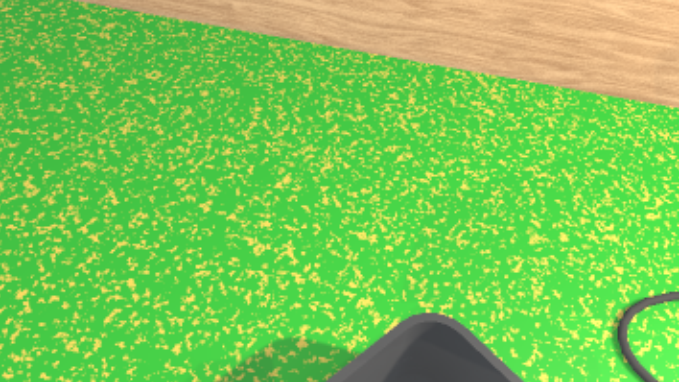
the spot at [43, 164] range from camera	0.38 metres
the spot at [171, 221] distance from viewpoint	0.35 metres
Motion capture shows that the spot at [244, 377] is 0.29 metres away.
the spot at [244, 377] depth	0.29 metres
